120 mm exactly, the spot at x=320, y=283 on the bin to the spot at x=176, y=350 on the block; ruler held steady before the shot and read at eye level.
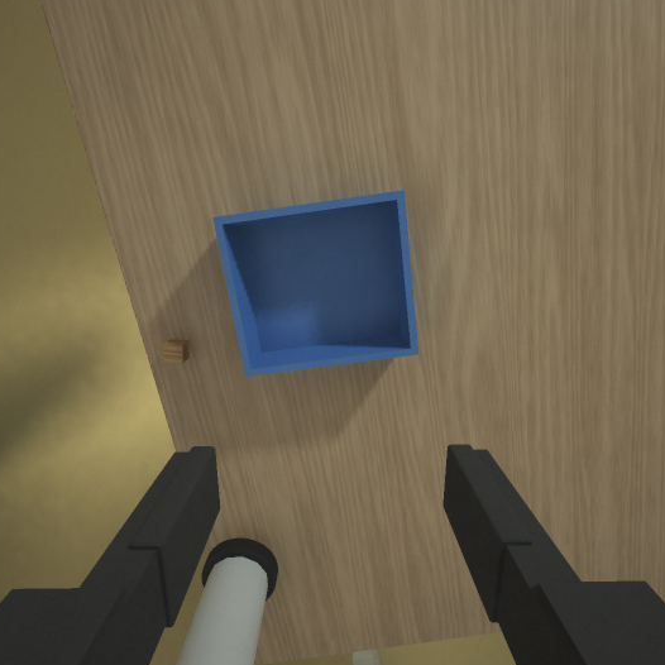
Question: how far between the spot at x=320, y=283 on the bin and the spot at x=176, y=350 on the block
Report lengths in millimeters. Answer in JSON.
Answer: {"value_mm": 120}

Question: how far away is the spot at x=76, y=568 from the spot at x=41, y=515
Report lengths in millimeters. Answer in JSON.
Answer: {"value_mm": 181}

